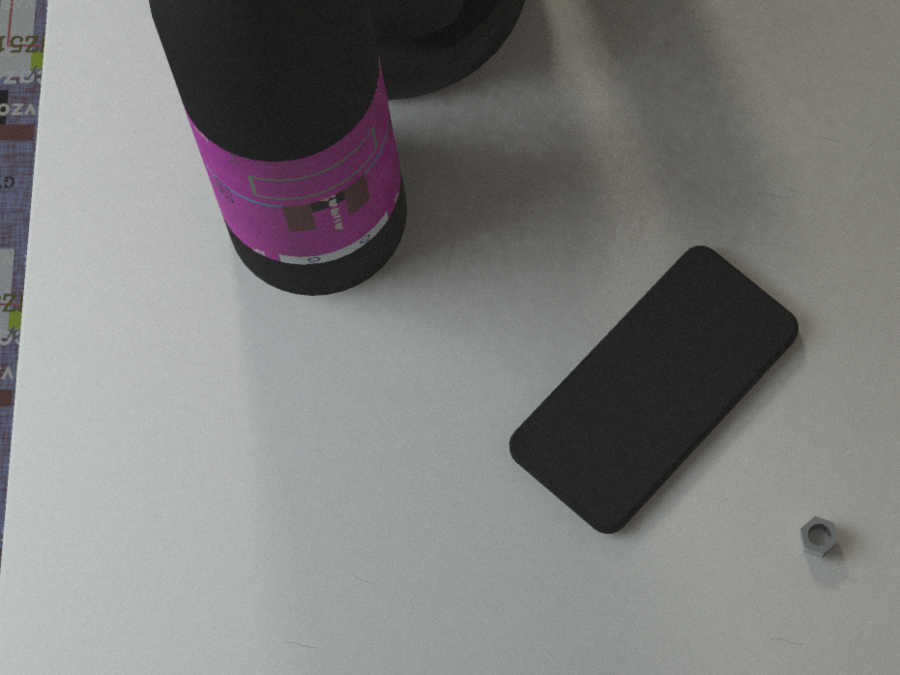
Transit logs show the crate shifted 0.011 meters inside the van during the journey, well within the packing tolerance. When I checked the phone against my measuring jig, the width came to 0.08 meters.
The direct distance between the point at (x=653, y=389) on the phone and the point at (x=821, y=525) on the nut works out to 0.12 meters.
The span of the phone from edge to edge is 0.08 meters.
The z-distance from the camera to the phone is 1.48 meters.
